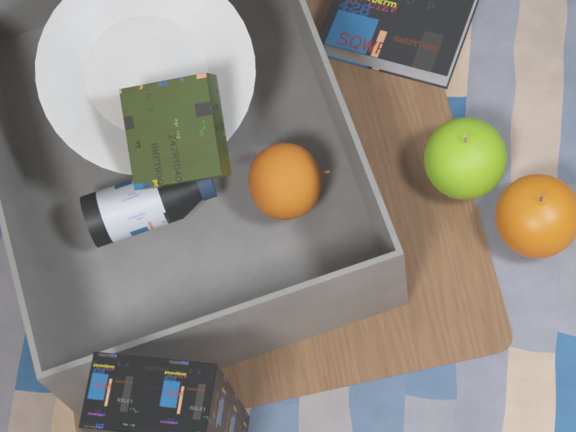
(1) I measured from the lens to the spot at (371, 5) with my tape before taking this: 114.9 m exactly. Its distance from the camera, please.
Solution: I think there's been a mix-up: it looks like 114.9 cm, not 114.9 m.
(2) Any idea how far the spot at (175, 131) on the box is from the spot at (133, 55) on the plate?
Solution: ~10.9 cm.
